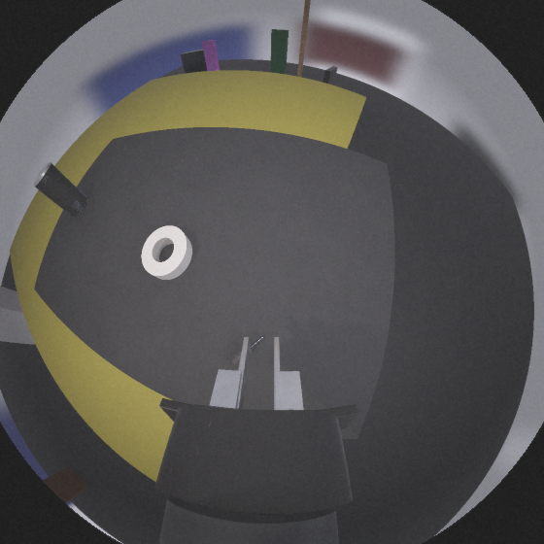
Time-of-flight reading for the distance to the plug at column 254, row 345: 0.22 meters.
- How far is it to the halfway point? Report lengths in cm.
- 11 cm
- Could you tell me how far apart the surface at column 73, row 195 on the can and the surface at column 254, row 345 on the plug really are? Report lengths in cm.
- approx. 49.7 cm
